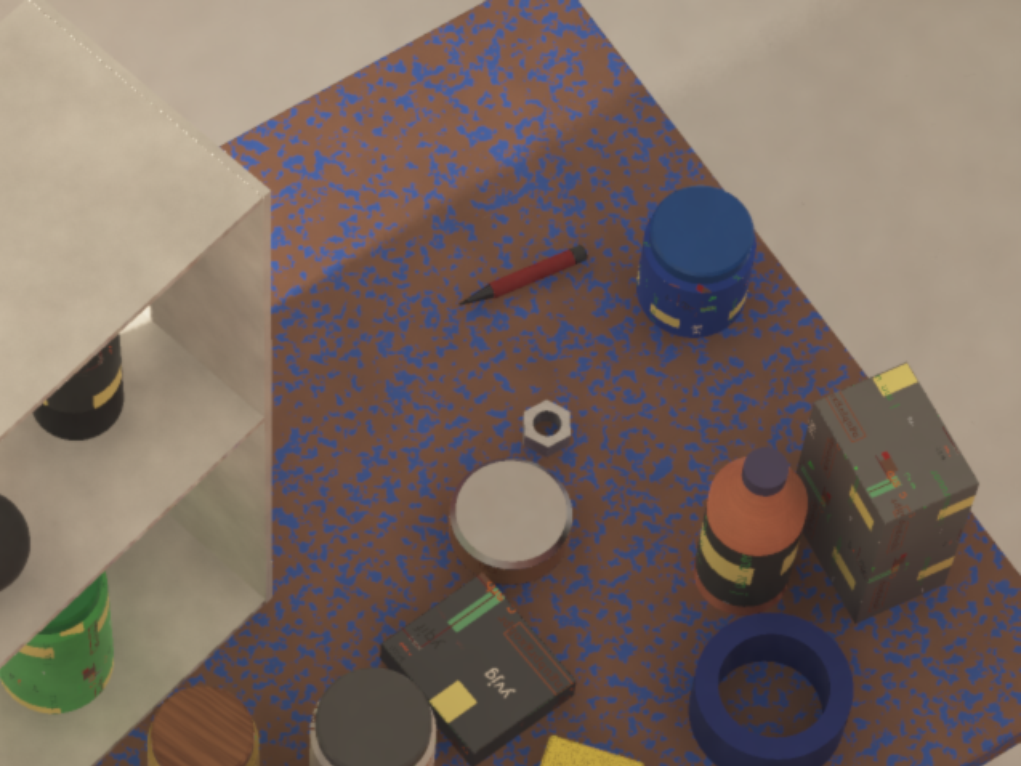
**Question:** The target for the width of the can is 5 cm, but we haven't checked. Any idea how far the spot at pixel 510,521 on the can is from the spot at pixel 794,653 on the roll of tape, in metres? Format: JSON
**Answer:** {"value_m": 0.21}

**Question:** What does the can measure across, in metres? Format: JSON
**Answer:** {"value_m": 0.08}

